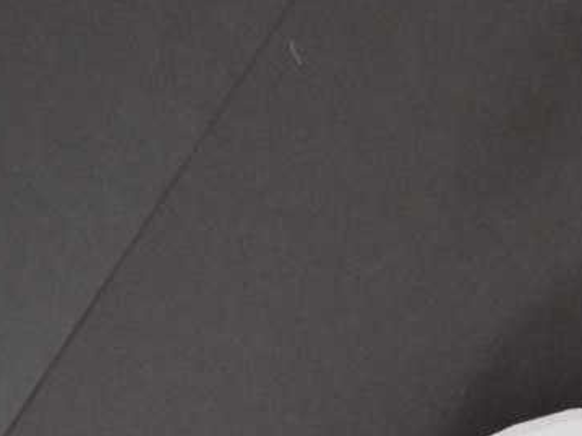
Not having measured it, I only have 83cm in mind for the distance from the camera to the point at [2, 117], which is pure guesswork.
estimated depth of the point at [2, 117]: 91.3cm
